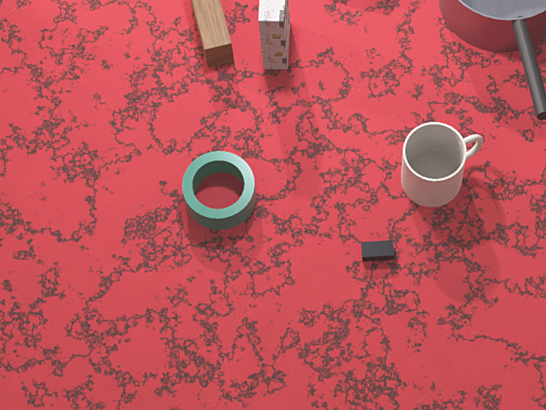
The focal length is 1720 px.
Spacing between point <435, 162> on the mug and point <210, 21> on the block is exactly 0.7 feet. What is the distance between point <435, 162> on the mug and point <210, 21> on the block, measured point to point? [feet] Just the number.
0.7
